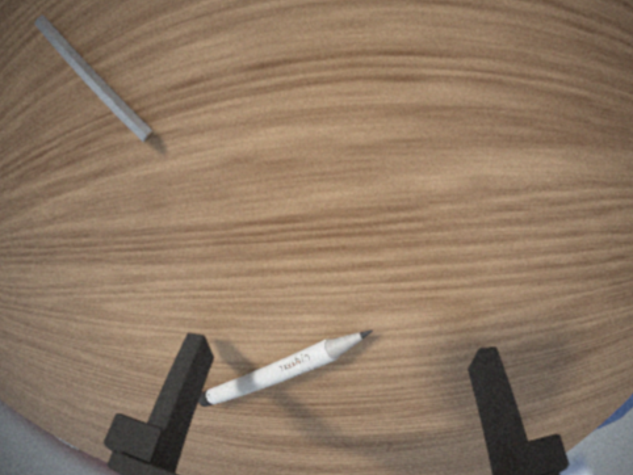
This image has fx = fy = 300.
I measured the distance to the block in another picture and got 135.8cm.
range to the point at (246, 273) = 9.1cm
